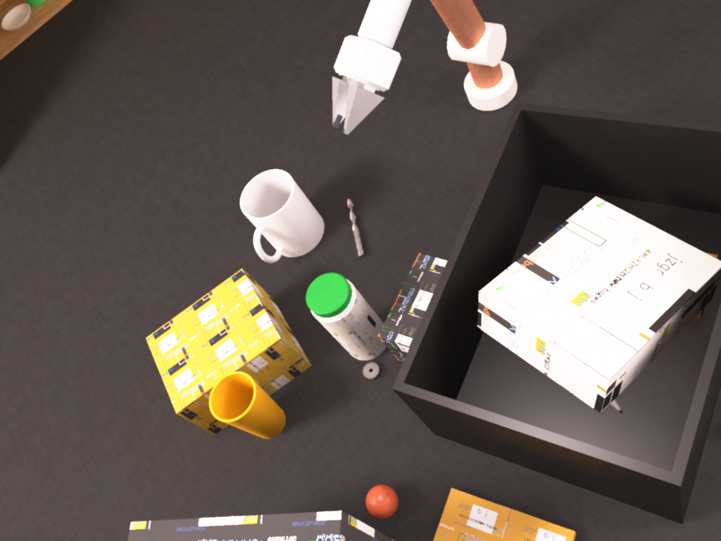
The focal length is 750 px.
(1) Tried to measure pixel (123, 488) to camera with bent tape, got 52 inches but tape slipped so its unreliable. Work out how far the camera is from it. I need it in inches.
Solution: The camera is 42.8 inches from pixel (123, 488).
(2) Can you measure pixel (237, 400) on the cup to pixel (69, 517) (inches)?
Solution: I'd say 13 inches.
